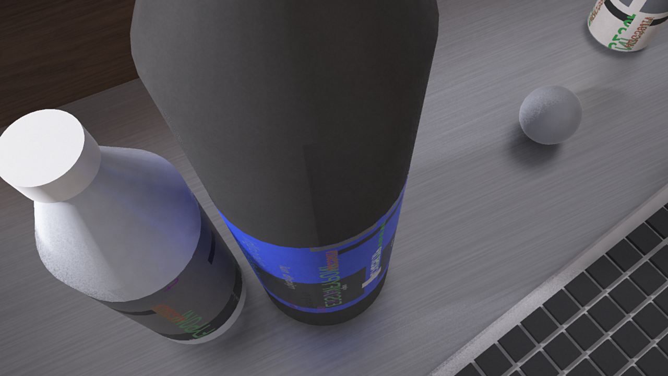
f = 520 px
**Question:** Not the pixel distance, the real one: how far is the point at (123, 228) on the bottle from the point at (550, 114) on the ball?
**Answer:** About 11.3 in, straight-line.

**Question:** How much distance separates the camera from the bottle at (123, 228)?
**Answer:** I'd estimate 7.9 in.

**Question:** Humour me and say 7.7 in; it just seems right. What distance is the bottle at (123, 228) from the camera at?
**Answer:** The bottle at (123, 228) sits about 7.9 in away.

